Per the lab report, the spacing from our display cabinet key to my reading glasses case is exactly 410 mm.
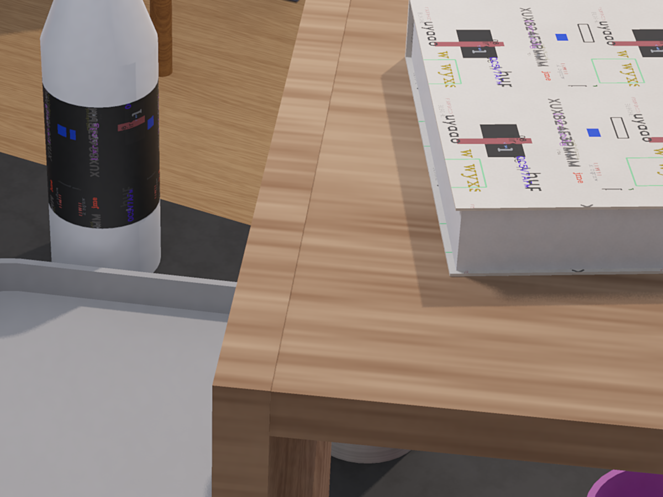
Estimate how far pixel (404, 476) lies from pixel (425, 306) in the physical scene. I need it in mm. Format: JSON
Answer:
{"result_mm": 404}
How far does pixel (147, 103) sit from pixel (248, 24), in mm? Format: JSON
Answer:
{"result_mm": 1676}
